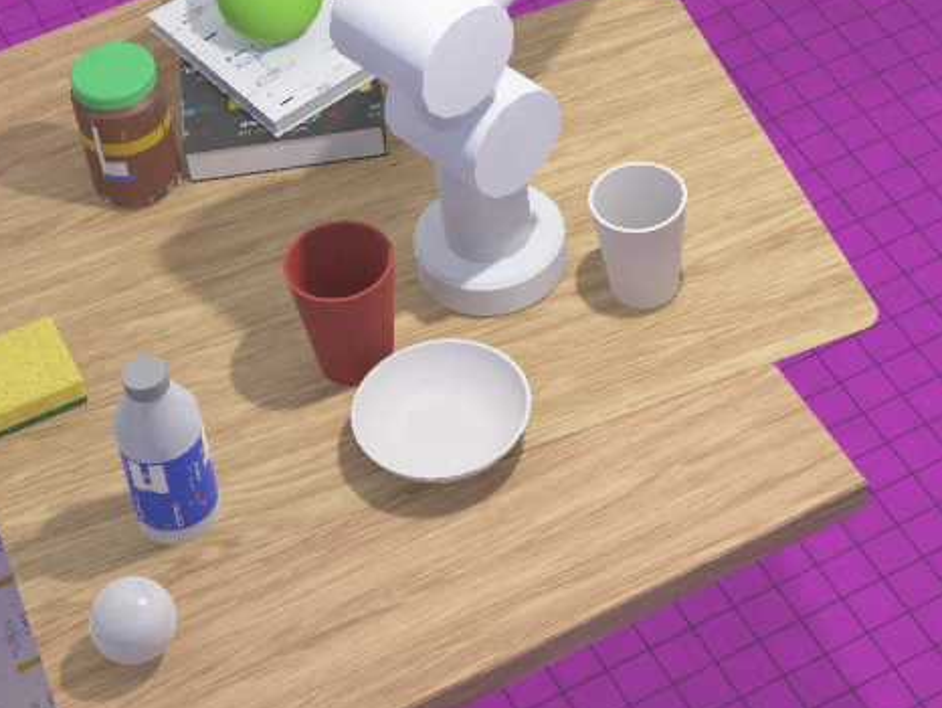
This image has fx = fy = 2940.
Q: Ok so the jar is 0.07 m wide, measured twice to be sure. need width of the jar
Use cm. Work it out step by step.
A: Physical size ≈ 7.0 cm (given)
No estimate is needed, so the answer is 7.0 cm.
